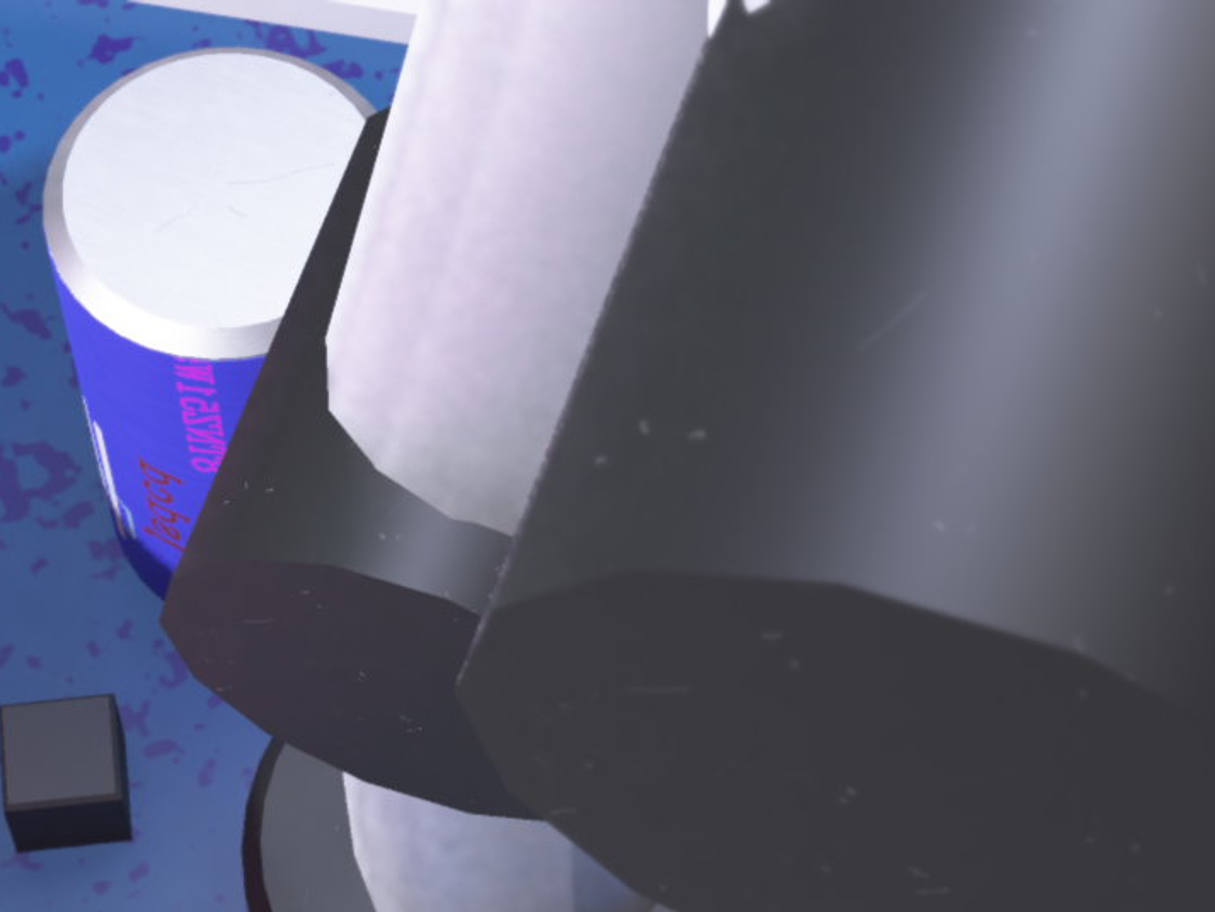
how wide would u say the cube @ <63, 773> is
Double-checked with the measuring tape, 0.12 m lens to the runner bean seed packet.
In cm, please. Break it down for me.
Distance ≈ 81.0 cm
Opposite edges: (2, 779), (127, 766)
Size in pixels = √((127 − 2)² + (779 − 766)²) = 126 px
Focal length ≈ 4170 px
Actual size = distance × size in pixels ÷ focal length = 81.0 × 126 ÷ 4170 = 2.4 cm
